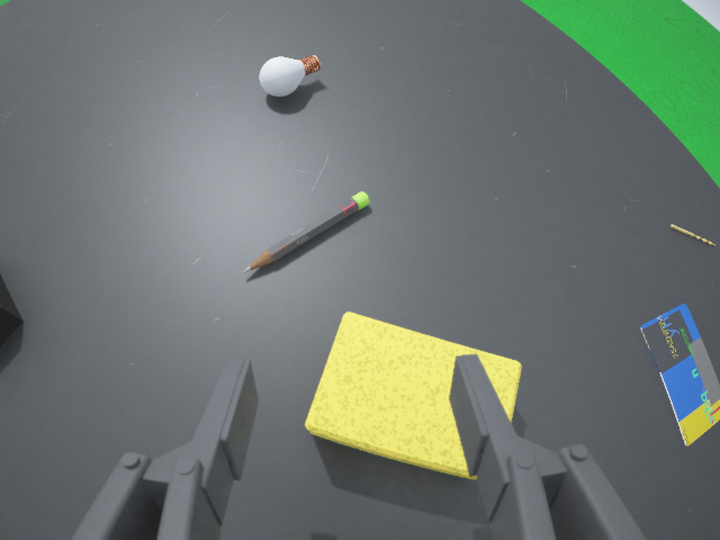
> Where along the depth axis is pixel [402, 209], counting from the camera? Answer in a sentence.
The distance between the lens and pixel [402, 209] is 252 mm.
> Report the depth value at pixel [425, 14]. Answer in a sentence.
Relative to the camera, pixel [425, 14] sits at a depth of 368 mm.
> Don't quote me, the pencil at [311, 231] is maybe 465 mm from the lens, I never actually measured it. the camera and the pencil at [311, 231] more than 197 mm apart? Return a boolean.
True
